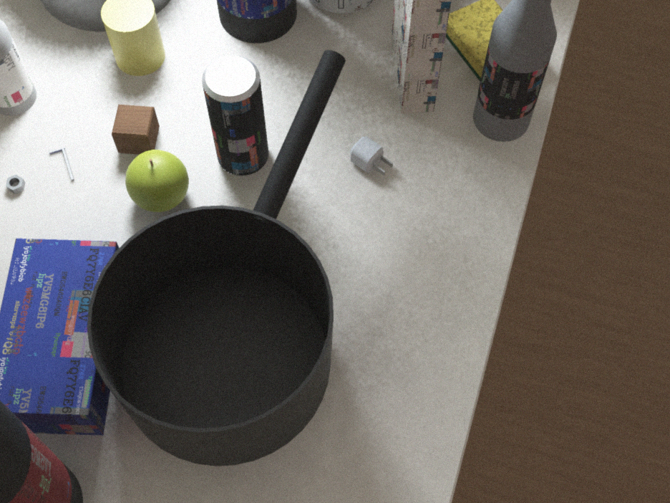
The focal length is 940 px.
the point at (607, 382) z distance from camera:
73 inches
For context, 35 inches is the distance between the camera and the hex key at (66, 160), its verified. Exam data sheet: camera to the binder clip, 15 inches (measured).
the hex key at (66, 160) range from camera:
35 inches
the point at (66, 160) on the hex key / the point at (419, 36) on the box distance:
14 inches
